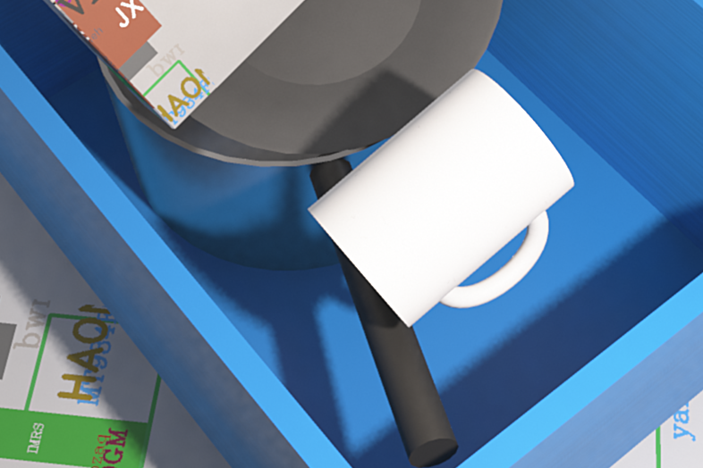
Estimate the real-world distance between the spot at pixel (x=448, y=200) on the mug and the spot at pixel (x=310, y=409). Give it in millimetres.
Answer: approx. 214 millimeters
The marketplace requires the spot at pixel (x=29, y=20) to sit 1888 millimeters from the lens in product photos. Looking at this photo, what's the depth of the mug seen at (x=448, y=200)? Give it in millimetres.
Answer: approx. 517 millimeters
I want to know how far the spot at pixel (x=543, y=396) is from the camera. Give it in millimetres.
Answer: approx. 695 millimeters
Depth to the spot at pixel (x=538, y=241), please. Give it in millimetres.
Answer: approx. 584 millimeters
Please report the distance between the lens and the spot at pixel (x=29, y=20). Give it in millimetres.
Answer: approx. 733 millimeters
